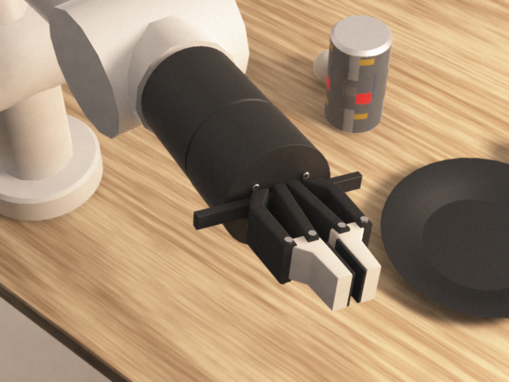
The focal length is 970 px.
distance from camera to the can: 102.2 centimetres.
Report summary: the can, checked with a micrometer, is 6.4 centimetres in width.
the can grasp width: 6.4 centimetres.
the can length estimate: 13.2 centimetres.
